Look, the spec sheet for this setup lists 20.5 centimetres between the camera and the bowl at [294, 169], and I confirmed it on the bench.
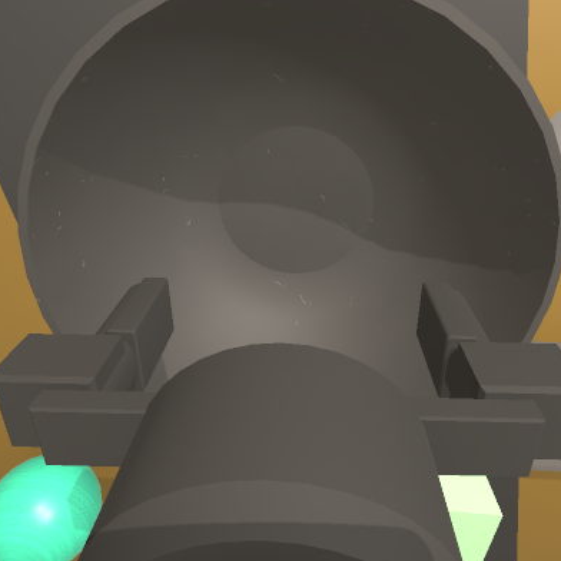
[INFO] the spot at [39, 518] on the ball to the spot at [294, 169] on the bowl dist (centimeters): 22.1
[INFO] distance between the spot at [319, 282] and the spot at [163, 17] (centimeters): 13.9
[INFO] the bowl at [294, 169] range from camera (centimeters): 20.5
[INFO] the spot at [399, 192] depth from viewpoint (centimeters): 20.5
